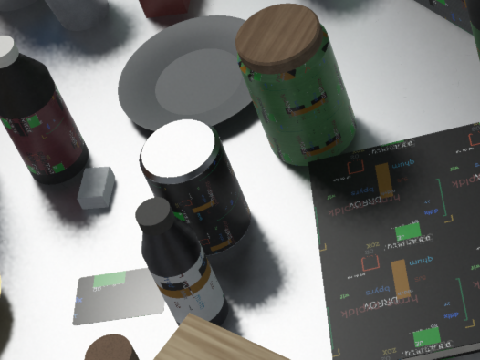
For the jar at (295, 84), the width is 0.08 m.
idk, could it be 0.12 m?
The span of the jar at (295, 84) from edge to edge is 0.08 m.
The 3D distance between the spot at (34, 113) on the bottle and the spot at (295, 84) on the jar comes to 0.26 m.
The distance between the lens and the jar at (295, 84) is 1.39 m.
